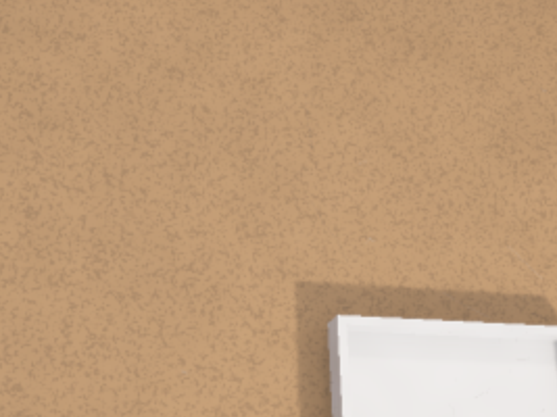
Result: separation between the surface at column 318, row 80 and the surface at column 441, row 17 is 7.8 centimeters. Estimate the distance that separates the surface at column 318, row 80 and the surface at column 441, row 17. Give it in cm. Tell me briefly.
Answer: I get 7.8 centimeters.
